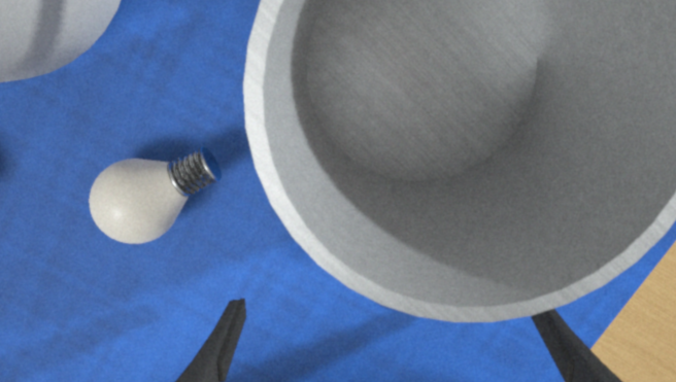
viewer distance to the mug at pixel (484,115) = 7.1 in.
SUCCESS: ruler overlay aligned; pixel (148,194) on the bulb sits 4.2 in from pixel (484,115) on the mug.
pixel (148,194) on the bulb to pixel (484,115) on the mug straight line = 4.2 in.
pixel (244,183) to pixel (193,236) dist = 1 in.
